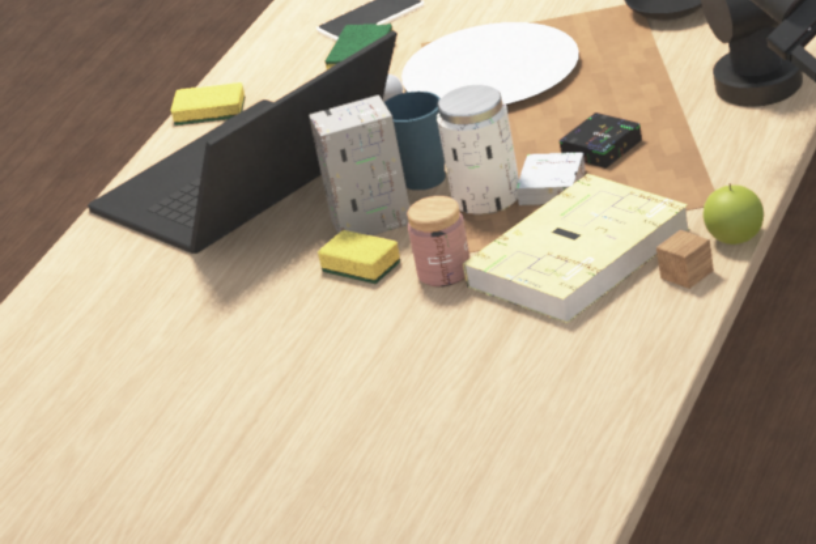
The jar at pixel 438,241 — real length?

0.11 m

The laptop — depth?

3.18 m

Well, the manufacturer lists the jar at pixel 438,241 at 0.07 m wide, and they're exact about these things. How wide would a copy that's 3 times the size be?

0.21 m

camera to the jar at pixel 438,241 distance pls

3.2 m

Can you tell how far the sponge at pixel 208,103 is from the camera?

3.73 m

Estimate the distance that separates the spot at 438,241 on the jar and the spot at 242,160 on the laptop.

0.31 m

